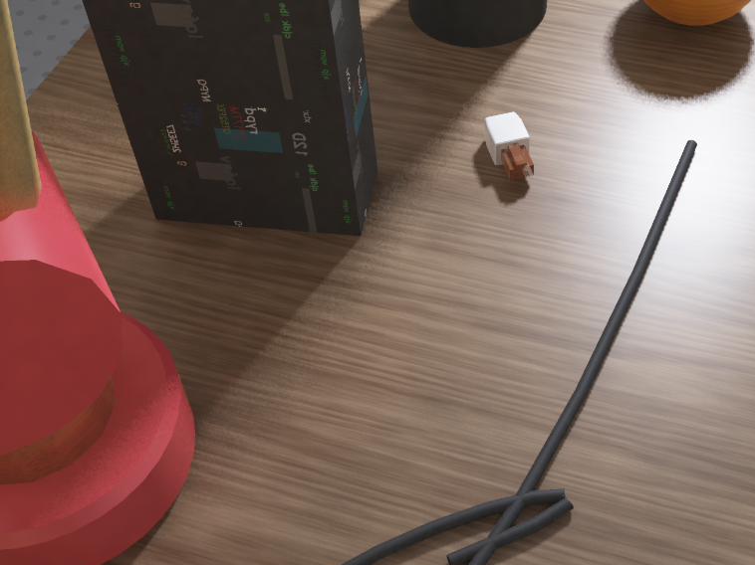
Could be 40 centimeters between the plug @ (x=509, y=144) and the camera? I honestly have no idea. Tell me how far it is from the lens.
53 centimeters.
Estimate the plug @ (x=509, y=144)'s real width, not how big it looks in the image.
1.9 centimeters.
